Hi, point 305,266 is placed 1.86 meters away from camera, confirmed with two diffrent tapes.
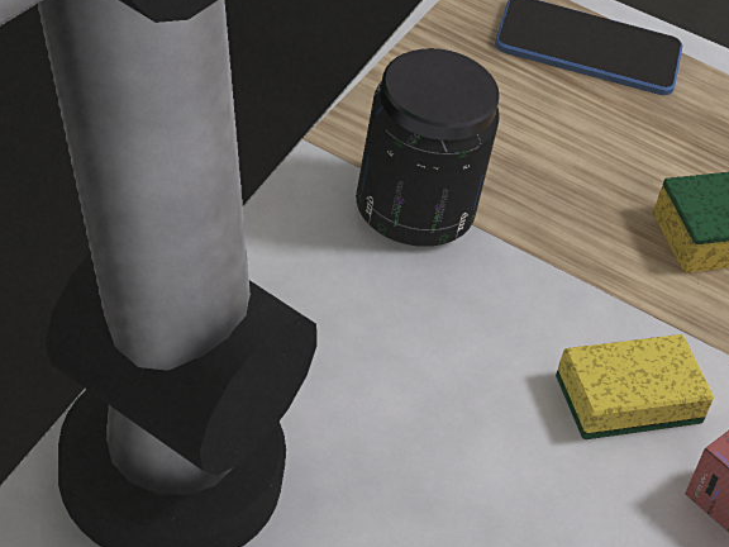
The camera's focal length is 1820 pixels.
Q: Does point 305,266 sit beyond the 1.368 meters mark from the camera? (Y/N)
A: Y.
